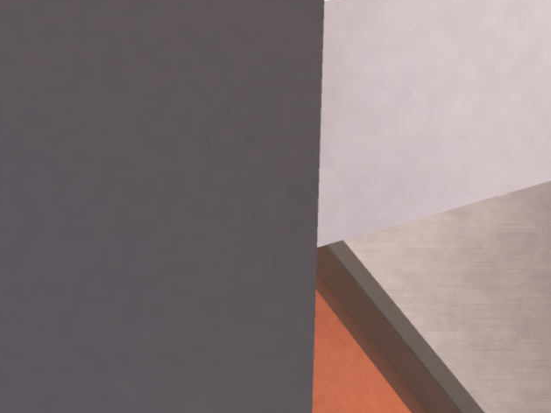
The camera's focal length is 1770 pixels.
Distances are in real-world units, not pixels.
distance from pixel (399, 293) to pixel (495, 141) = 51 centimetres
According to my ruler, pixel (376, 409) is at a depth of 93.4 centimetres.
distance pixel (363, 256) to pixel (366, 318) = 26.2 centimetres
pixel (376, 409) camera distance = 93.4 centimetres
